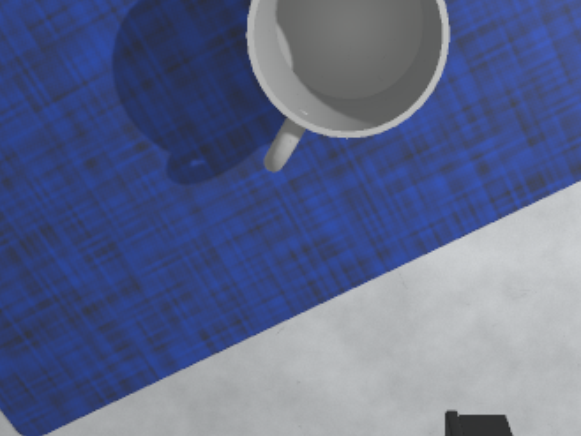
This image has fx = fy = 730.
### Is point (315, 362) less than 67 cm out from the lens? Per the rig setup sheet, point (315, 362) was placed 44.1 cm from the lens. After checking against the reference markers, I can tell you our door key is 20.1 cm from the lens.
yes

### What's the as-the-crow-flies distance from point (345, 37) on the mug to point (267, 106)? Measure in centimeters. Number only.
5.5

